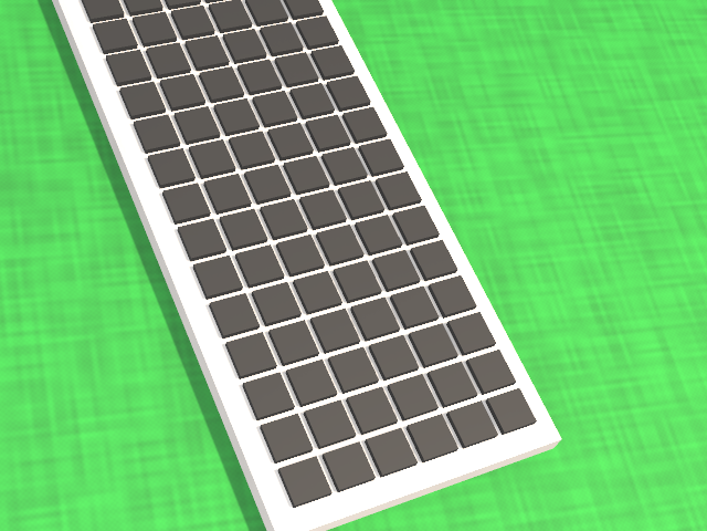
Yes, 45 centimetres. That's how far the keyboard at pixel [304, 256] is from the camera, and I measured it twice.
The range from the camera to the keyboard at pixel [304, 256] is 45 centimetres.
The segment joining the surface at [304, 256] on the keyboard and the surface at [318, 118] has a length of 6.4 centimetres.
